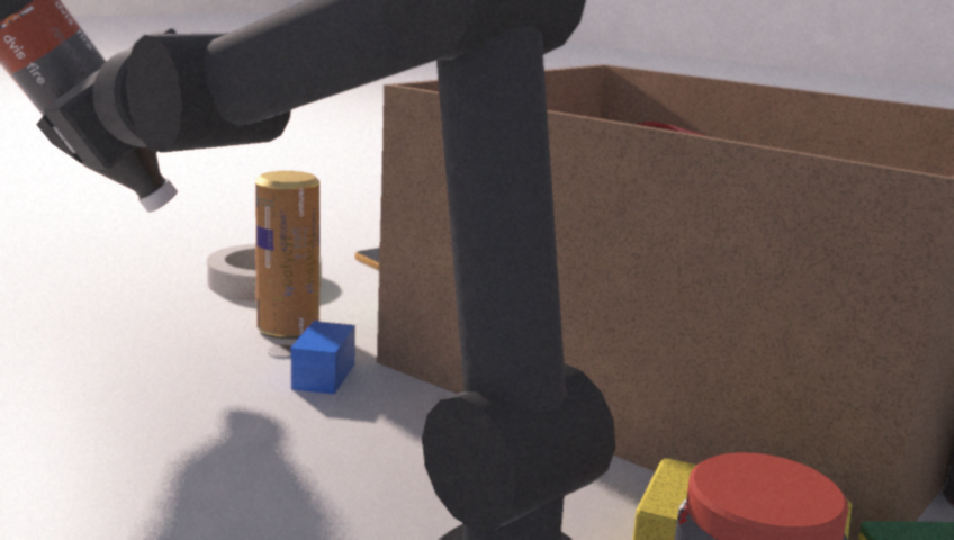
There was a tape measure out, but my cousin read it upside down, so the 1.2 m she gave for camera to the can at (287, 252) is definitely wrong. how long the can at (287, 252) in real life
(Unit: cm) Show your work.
Distance ≈ 83.7 cm
Endpoints: (287, 170), (287, 339)
Span in the image = 339 - 170 = 169 px
Focal length ≈ 1020 px
Real span = distance · span in the image / focal length = 83.7 · 169 / 1020 = 13.9 cm
